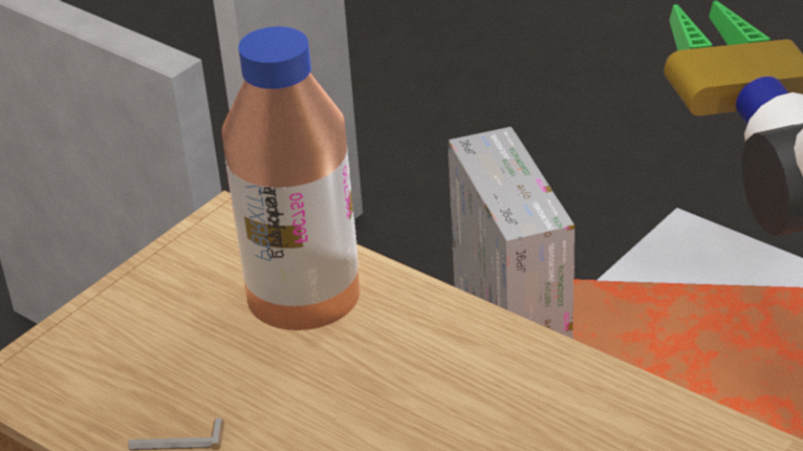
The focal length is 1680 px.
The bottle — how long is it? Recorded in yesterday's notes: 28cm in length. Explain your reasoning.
Actual size = 28.0 cm, as given
No estimate is needed, so the answer is 28.0 cm.
